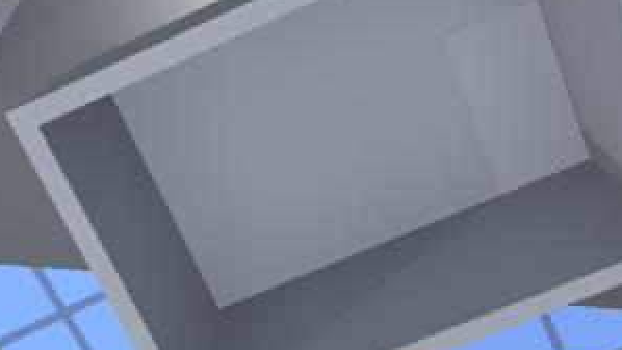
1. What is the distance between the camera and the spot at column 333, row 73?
0.315 m
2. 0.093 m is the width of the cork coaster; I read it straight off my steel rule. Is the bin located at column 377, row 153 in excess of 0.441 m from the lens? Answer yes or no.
No
